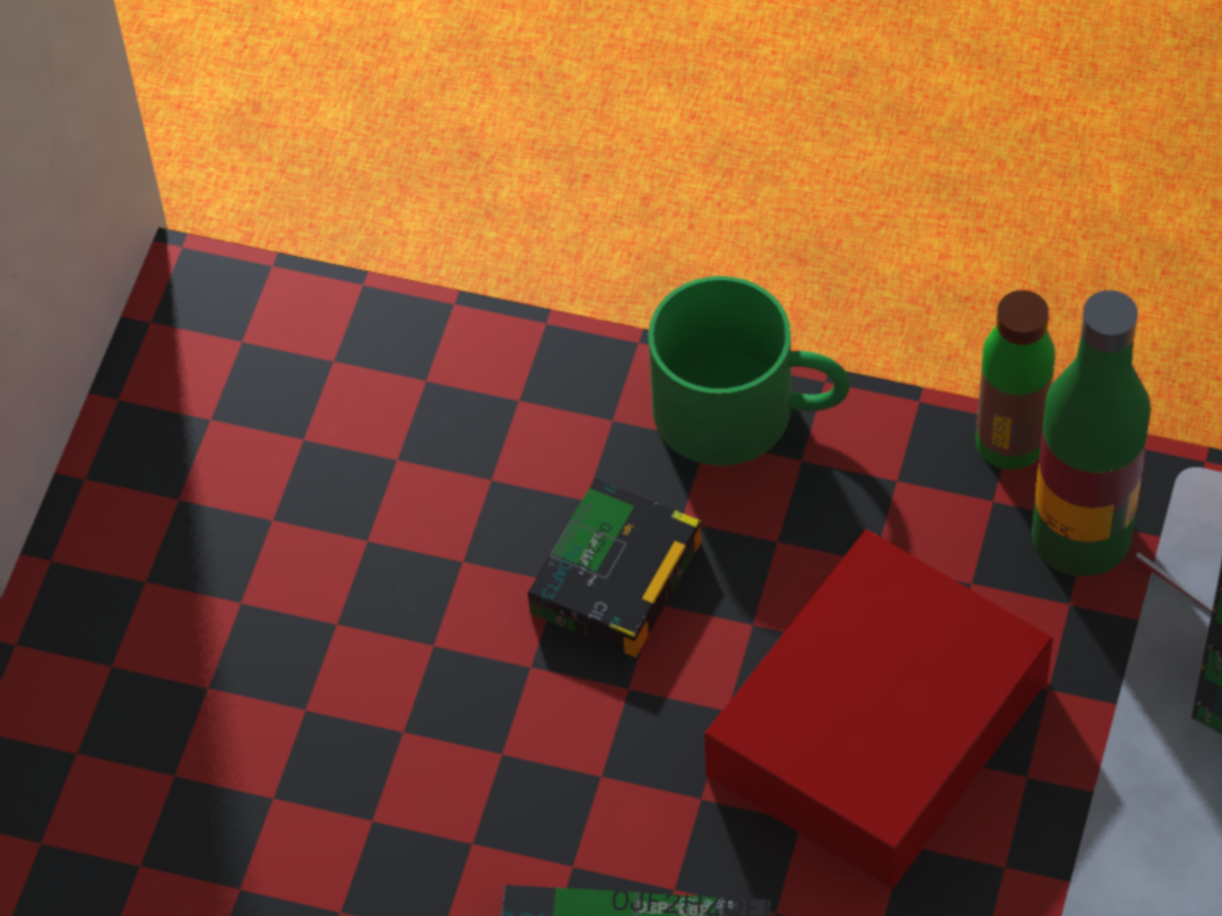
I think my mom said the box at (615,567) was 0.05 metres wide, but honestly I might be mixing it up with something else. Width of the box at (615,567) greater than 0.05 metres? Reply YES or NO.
YES
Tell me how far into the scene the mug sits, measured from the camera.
2.28 metres
